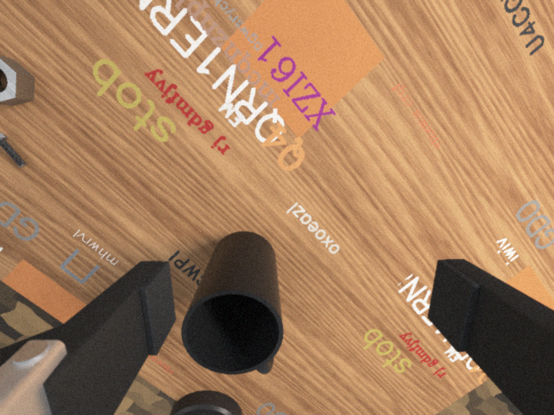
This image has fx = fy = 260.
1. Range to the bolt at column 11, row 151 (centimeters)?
22.1 cm
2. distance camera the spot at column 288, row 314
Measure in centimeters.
28.6 cm
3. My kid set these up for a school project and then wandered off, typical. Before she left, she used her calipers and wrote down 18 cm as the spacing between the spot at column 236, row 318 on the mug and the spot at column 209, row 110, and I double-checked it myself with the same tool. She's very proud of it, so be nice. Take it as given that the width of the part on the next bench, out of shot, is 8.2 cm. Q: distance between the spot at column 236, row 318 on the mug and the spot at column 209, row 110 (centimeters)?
18 cm
